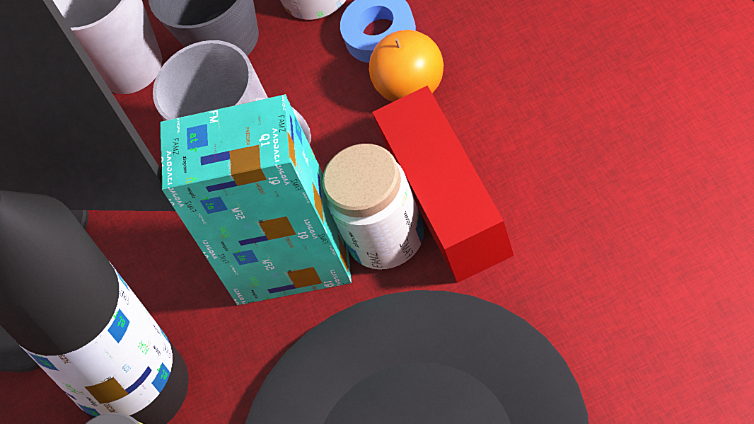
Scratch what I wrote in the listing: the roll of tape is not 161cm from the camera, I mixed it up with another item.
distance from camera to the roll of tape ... 135.1cm
